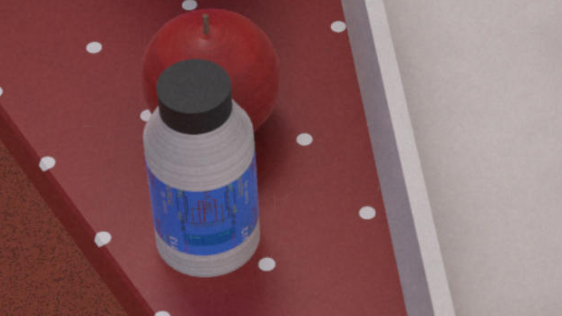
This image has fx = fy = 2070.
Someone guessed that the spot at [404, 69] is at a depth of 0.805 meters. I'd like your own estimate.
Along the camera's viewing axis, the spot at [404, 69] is 0.967 meters out.
